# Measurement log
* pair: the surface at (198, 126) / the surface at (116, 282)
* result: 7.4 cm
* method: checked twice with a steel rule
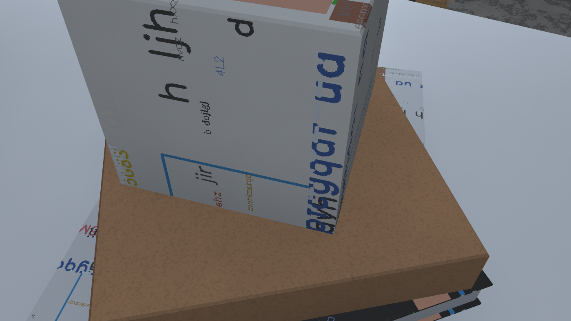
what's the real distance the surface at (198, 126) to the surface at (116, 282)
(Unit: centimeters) 7.4 cm
